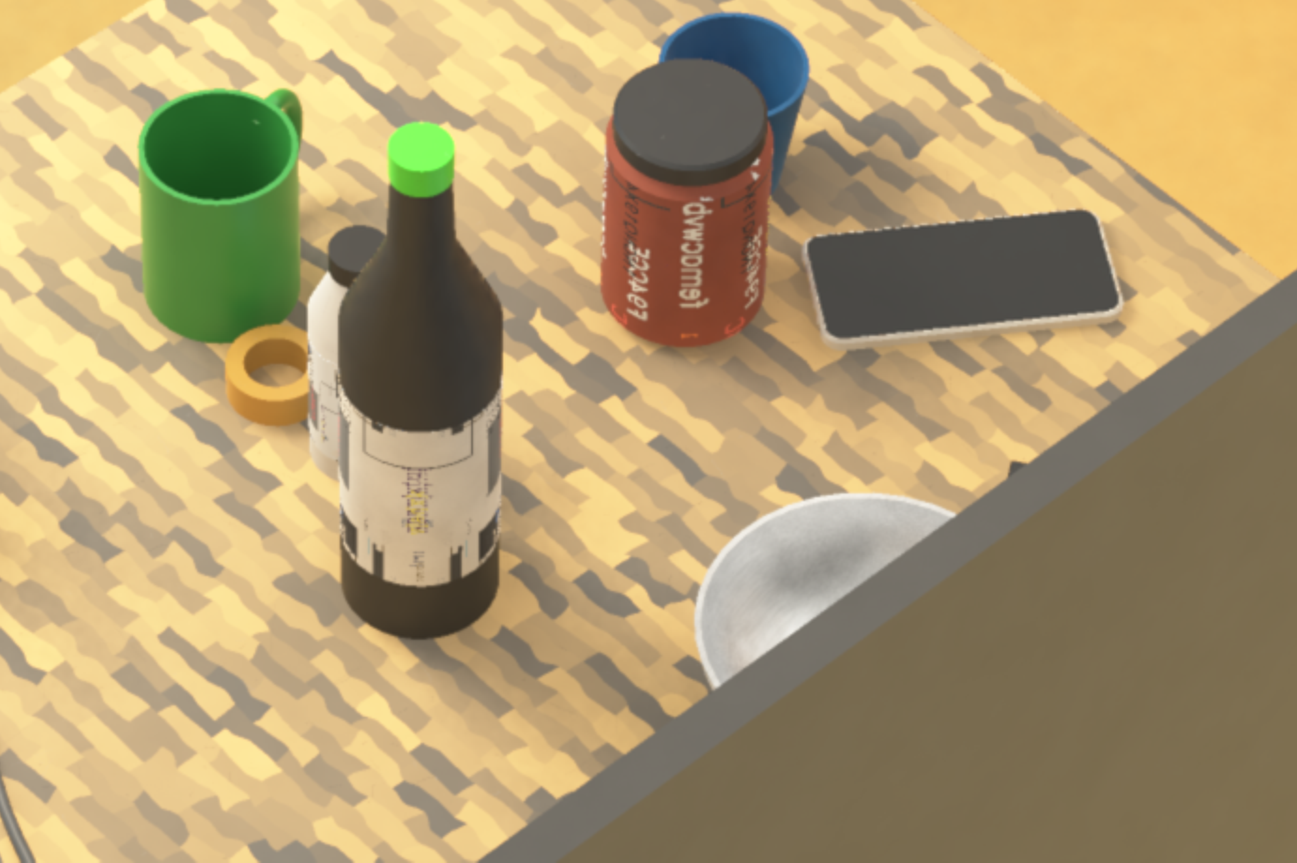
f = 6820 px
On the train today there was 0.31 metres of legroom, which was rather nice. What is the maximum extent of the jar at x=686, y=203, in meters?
0.15 metres.
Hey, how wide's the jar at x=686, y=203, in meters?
0.08 metres.
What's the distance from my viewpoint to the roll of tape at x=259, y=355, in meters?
3.34 metres.
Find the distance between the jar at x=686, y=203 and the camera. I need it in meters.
3.29 metres.
